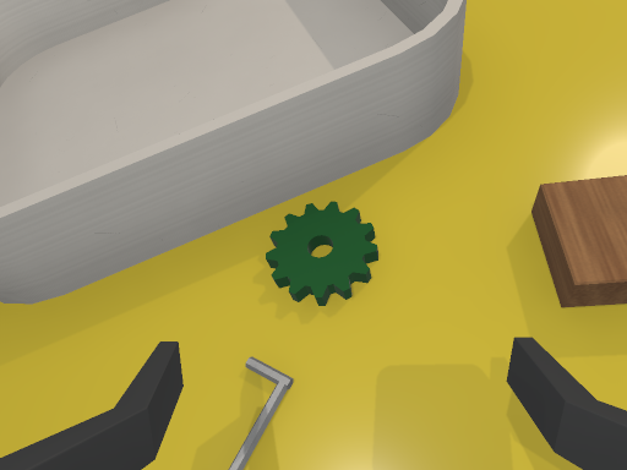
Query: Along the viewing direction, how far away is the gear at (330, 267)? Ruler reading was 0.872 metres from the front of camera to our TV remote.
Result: 0.172 metres from the camera.
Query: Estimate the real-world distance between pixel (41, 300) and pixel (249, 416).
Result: Somewhere around 0.114 metres.
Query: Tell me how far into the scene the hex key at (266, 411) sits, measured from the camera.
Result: I'd estimate 0.15 metres.
